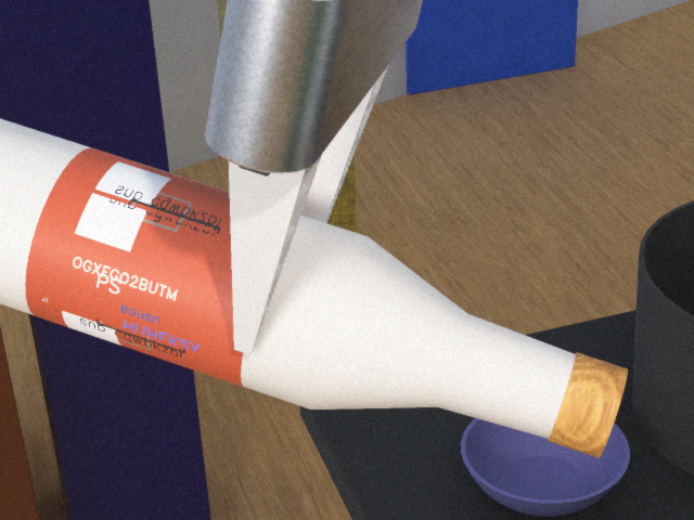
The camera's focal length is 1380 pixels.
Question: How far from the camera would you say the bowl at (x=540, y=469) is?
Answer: ~877 mm

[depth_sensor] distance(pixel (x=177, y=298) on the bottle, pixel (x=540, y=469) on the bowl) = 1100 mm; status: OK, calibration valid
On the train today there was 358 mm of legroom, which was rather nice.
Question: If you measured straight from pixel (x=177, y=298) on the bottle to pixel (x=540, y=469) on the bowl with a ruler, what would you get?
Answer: 1100 mm

